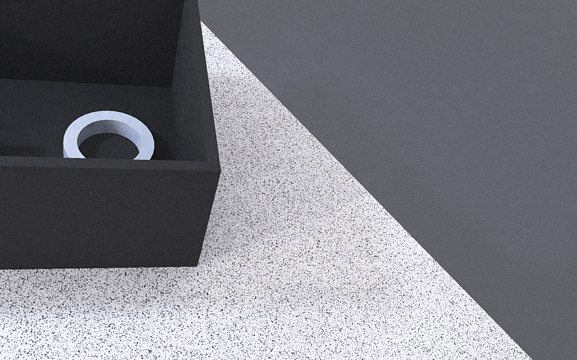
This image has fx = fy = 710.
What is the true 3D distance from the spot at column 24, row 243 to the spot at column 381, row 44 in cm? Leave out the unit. 177
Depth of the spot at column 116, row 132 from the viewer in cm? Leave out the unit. 90
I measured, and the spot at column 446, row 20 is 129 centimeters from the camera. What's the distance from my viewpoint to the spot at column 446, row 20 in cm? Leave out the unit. 129
